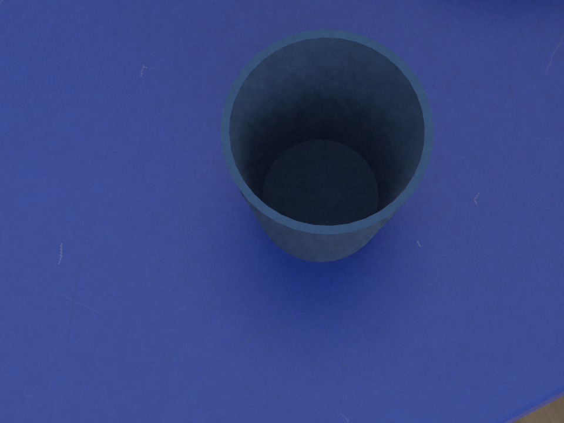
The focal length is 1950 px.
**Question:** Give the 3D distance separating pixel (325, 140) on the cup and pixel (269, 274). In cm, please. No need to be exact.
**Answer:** approx. 6 centimetres

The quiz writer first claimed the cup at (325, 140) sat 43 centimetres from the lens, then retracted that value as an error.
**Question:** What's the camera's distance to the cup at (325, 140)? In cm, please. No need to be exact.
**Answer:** approx. 76 centimetres

